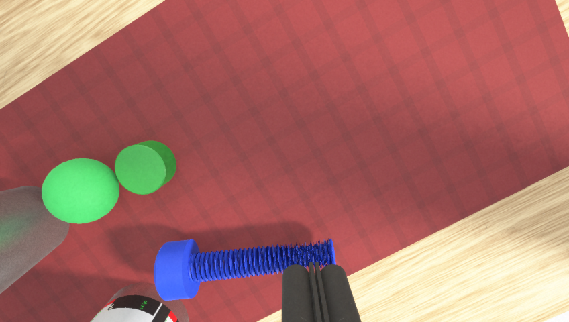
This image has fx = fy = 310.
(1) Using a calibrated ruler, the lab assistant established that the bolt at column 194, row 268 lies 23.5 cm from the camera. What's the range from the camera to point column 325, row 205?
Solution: Depth: 25.6 cm.
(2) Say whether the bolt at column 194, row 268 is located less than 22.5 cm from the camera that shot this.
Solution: no
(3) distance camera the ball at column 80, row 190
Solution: The camera is 21 cm from the ball at column 80, row 190.
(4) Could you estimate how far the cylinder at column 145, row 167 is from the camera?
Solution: The depth is 22.7 cm.
